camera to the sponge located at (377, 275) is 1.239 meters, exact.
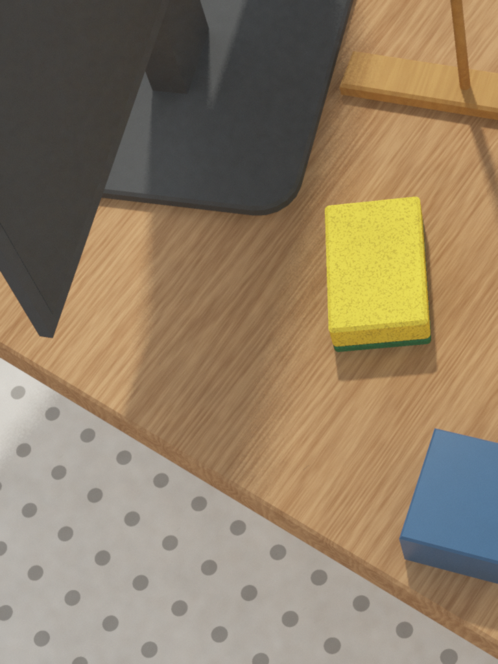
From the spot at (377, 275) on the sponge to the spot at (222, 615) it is 0.973 meters.
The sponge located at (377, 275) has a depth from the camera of 1.239 meters.
